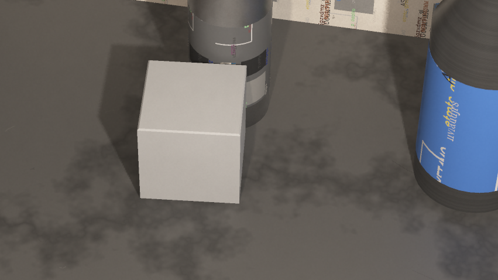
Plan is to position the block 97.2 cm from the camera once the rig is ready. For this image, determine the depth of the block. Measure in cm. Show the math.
Actual size ≈ 5.1 cm
Endpoints: (137, 128), (244, 134)
Size in pixels = √((244 - 137)² + (134 - 128)²) = 107 px
Focal length ≈ 1550 px
Distance from the camera = focal length × actual size / size in pixels = 1550 × 5.1 / 107 = 73.9 cm
